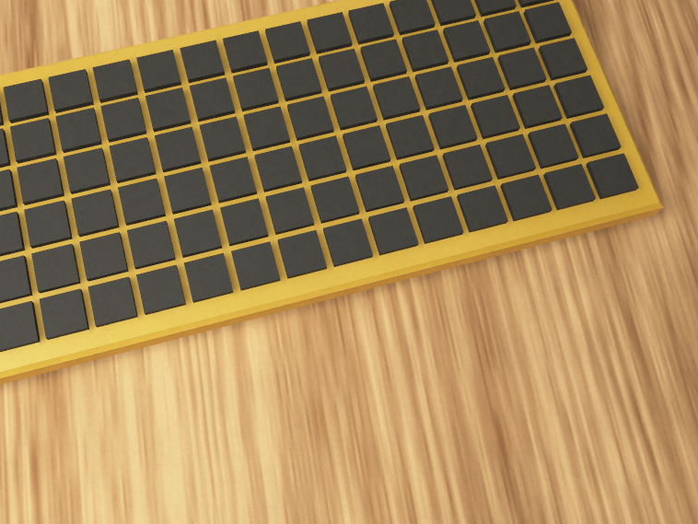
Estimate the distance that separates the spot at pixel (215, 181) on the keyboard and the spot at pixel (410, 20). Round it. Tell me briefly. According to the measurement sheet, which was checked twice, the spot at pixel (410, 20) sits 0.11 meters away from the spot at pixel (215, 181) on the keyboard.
You said it's 0.11 meters.
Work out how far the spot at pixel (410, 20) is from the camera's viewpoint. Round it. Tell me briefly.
That's 0.33 meters.
